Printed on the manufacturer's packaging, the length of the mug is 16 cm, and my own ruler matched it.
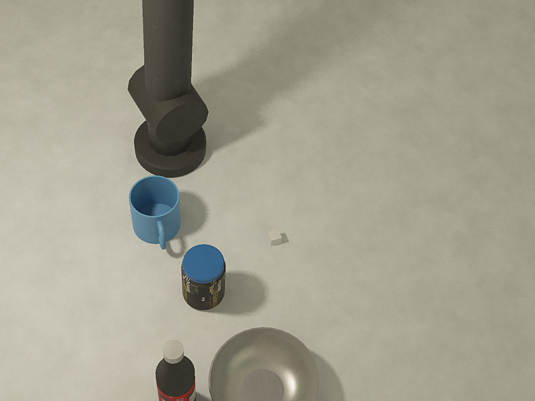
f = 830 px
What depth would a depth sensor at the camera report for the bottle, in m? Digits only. 1.56
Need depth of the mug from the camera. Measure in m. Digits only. 2.01
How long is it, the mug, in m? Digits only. 0.16
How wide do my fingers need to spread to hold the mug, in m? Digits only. 0.11
